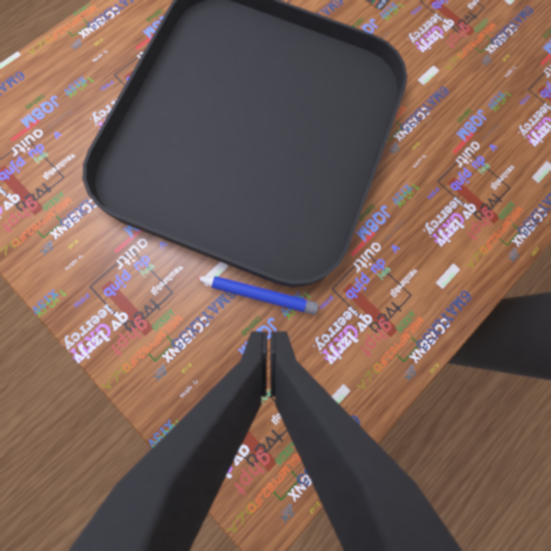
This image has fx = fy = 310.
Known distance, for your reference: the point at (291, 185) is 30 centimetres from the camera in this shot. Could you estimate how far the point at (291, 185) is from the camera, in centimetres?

30

